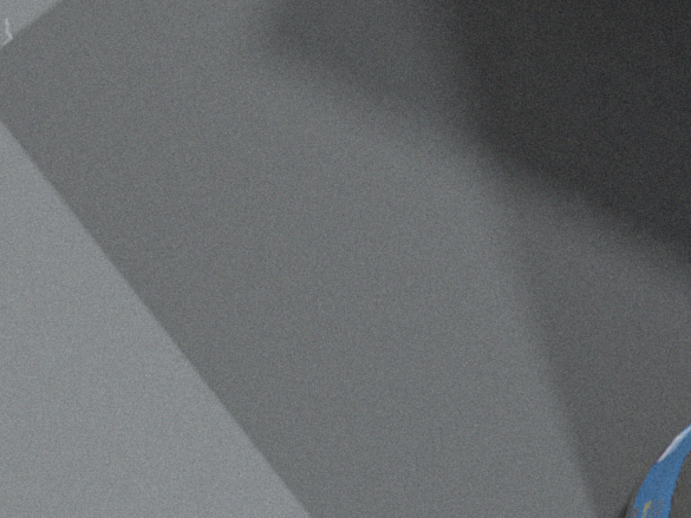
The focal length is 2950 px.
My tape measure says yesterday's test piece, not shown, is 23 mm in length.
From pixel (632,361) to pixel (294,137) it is 63 mm.
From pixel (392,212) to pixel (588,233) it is 31 mm.
